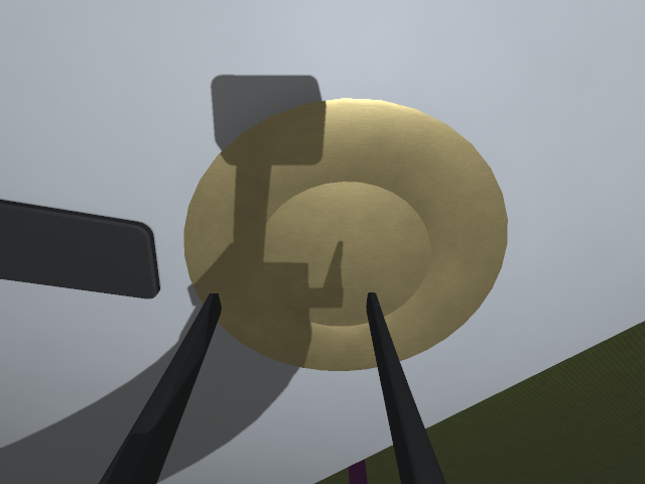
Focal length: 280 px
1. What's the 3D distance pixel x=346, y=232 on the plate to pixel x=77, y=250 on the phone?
Around 20.2 cm
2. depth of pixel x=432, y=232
Around 20.7 cm
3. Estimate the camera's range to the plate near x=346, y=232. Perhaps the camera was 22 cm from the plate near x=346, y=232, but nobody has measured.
Around 20.8 cm
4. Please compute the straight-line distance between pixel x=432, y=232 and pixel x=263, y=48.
Around 16 cm
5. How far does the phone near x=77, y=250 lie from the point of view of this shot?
Around 21.1 cm
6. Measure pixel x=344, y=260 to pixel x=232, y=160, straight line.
Around 10.8 cm
